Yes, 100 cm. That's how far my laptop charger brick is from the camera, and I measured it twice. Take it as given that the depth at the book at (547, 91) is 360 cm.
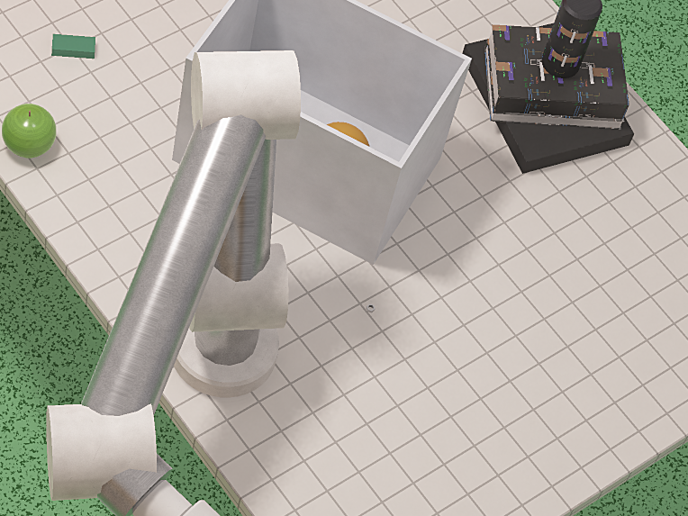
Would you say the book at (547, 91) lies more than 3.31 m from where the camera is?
Yes.

